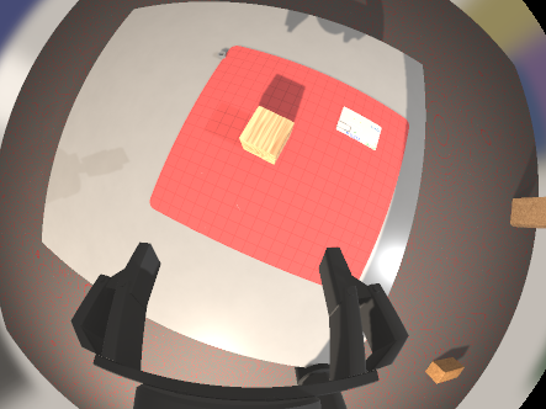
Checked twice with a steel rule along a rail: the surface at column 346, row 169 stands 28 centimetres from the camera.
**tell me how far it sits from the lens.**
28 centimetres

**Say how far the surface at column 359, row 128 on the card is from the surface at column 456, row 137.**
about 149.9 centimetres

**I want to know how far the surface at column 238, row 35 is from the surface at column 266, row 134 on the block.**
about 23.3 centimetres

